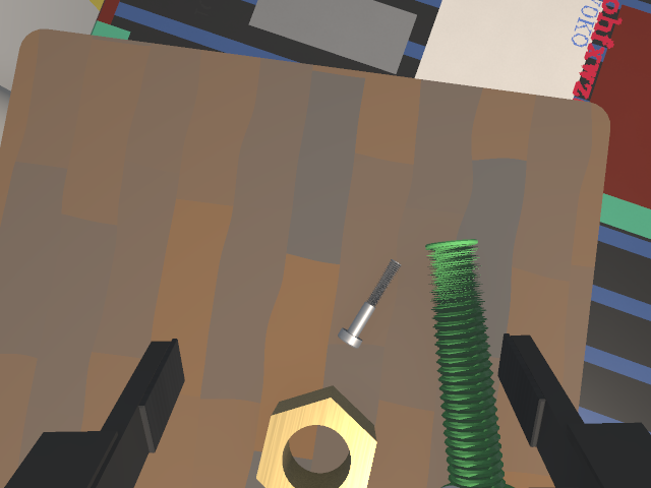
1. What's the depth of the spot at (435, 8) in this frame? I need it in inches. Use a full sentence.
The range from the camera to the spot at (435, 8) is 8.1 in.
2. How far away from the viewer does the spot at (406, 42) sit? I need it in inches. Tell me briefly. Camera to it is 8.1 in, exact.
The depth at the spot at (406, 42) is 8.1 in.
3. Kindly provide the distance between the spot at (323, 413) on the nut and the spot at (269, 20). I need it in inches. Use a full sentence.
As the crow flies, the spot at (323, 413) on the nut to the spot at (269, 20) is 6.2 in.
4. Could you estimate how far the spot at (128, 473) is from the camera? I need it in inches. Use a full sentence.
Along the camera's viewing axis, the spot at (128, 473) is 4.2 in out.
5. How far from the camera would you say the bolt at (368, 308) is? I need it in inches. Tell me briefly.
The bolt at (368, 308) sits 7.5 in from the camera.
